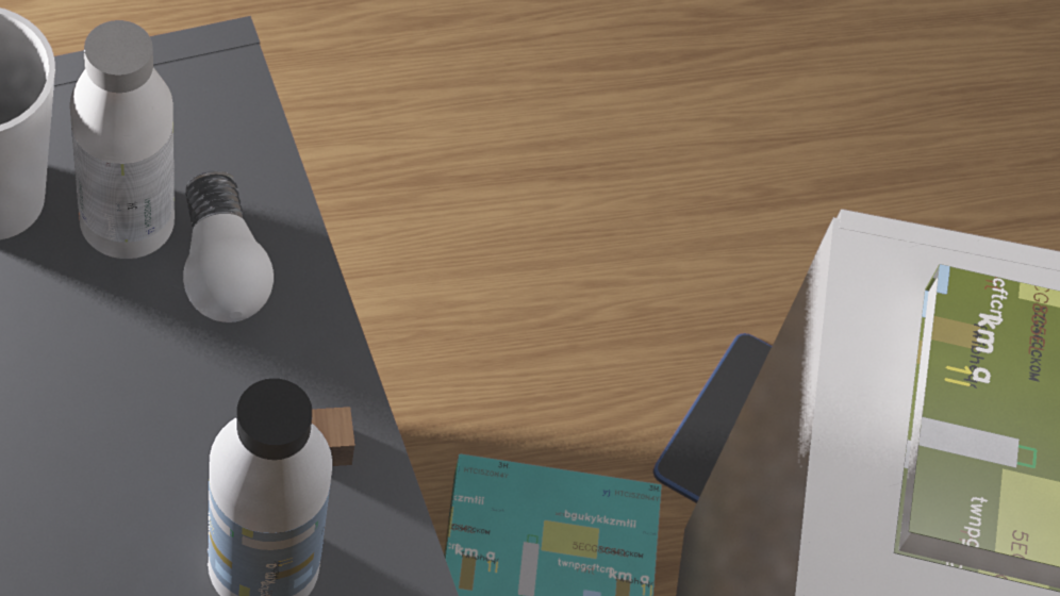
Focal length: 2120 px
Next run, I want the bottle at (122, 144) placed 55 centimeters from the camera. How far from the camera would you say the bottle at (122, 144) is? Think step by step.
Actual size ≈ 4.5 cm
Edges: (72, 142), (172, 136)
Size in the image = √((172 - 72)² + (142 - 136)²) = 100 px
Distance = focal length · actual size / size in the image = 2120 · 4.5 / 100 = 95.4 cm
